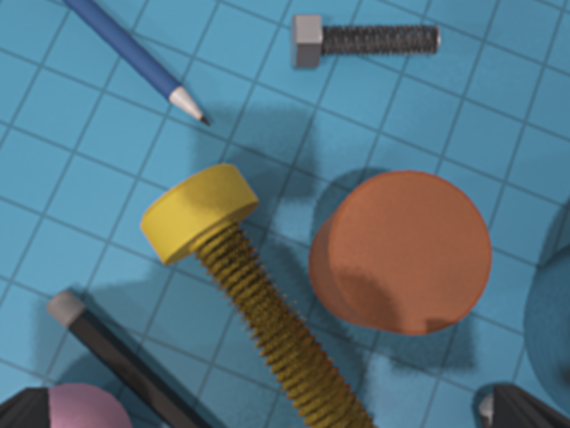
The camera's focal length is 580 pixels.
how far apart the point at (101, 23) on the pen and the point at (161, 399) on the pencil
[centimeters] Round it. About 14 centimetres.
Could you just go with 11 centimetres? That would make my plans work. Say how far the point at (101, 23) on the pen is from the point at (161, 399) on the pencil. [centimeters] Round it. About 14 centimetres.
